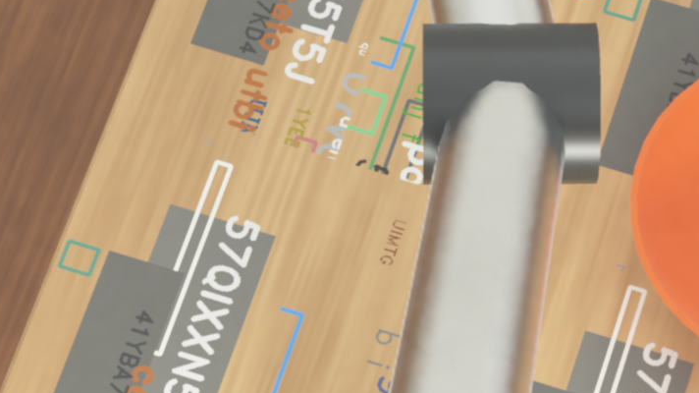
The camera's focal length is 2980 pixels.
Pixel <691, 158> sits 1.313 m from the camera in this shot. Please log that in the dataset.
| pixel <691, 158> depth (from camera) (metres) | 1.313 |
